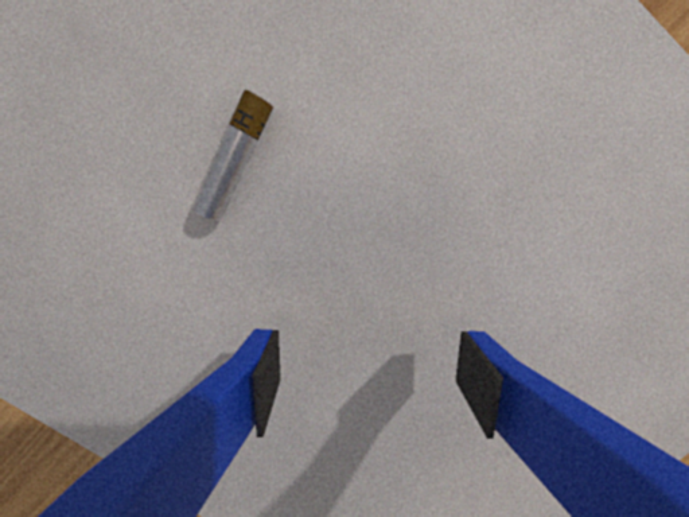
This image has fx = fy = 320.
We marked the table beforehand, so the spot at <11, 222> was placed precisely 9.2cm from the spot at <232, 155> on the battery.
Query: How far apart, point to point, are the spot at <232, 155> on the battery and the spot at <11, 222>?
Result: 9.2cm
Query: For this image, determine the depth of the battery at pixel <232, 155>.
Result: 10.6cm
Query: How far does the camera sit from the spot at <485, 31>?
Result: 10.7cm
